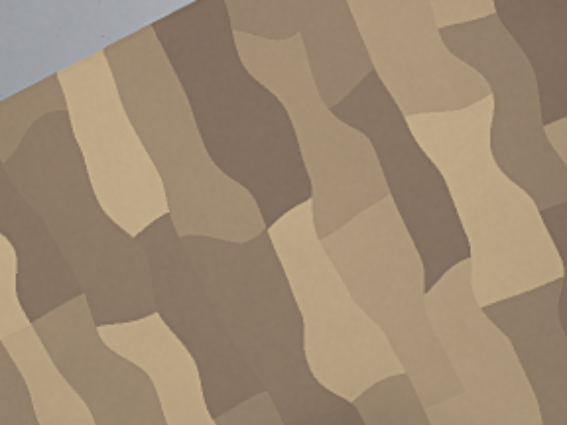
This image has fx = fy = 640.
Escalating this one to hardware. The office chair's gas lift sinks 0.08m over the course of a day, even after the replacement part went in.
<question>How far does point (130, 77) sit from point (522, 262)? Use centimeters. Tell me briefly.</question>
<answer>In the real scene, point (522, 262) and point (130, 77) are separated by 13.2cm, point to point.</answer>
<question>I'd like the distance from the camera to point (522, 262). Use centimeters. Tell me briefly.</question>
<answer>Point (522, 262) has a depth from the camera of 19.7cm.</answer>
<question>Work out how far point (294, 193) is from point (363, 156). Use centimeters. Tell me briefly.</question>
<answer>A string stretched from point (294, 193) to point (363, 156) would measure 2.4cm.</answer>
